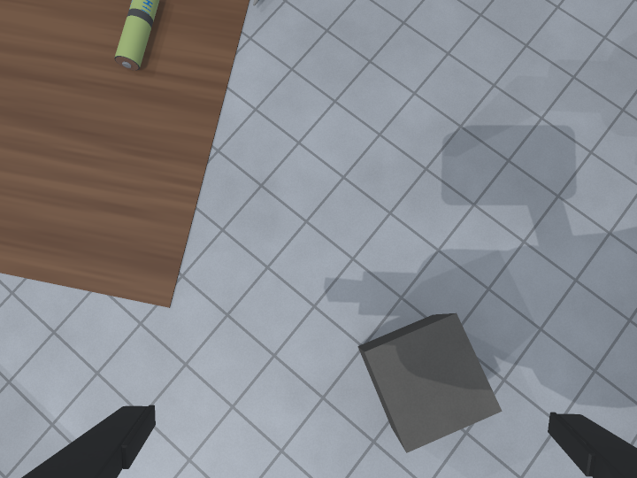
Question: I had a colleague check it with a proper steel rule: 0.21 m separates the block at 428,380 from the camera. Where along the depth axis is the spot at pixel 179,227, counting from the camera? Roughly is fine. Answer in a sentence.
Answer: The camera is 0.28 m from the spot at pixel 179,227.

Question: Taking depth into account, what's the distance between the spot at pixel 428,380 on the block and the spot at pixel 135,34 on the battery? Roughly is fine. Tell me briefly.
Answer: Straight line: 0.28 m.

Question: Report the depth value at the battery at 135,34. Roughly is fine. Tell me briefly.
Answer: 0.29 m.

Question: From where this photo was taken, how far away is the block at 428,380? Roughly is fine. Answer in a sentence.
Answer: It's 0.21 m away.

